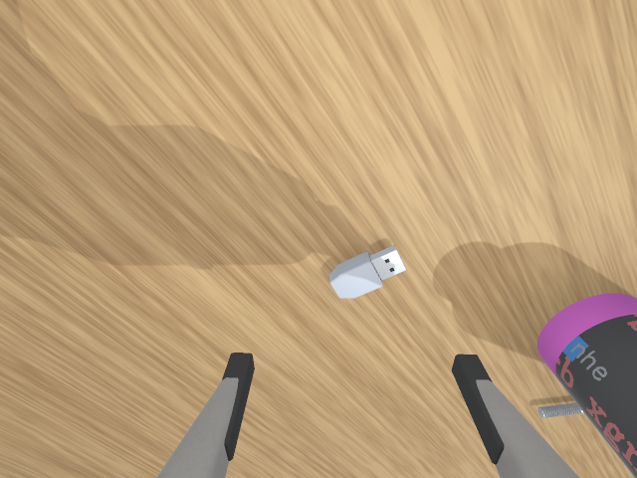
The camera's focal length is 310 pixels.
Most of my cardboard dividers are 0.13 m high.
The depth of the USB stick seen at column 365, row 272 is 0.134 m.
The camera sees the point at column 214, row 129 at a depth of 0.117 m.
